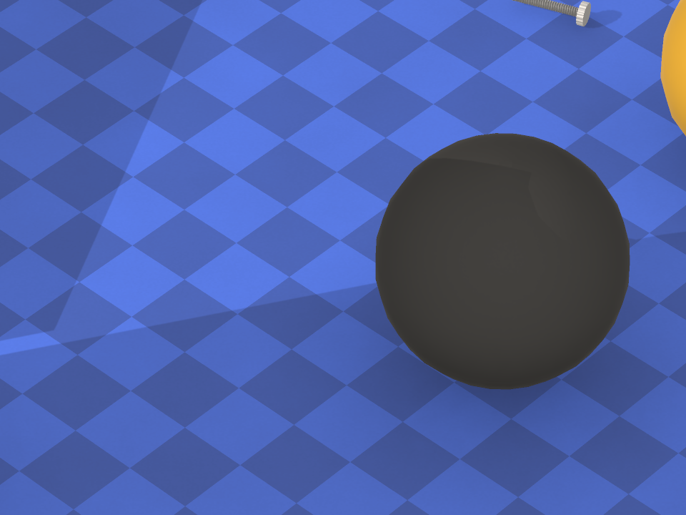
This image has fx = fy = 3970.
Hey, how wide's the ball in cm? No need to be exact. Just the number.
7
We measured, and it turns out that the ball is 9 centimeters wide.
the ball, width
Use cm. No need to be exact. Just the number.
9
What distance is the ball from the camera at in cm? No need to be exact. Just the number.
138
